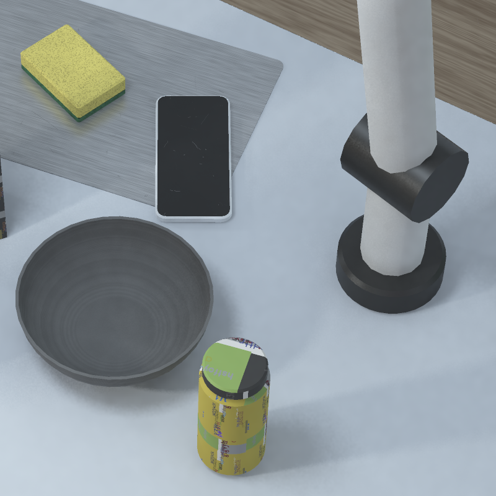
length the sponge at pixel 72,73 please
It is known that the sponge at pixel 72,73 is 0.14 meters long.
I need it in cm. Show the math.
True span = 14.0 cm, as given
No estimate is needed, so the answer is 14.0 cm.
